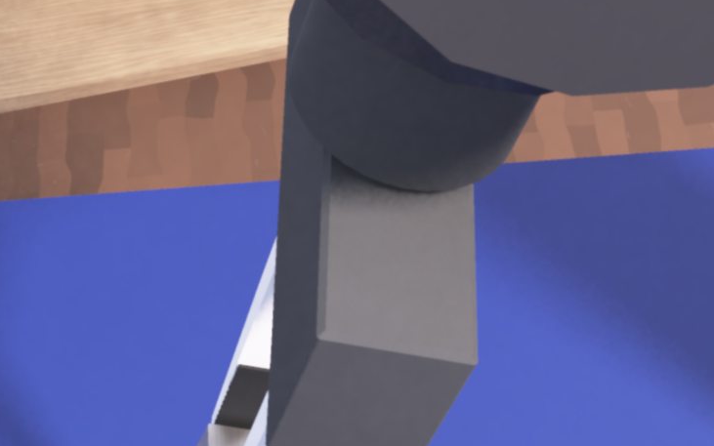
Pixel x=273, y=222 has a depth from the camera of 0.754 metres.
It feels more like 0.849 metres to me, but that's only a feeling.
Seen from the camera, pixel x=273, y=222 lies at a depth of 0.754 metres.
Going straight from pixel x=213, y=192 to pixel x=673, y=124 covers 0.941 metres.
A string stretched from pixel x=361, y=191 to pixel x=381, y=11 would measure 0.061 metres.
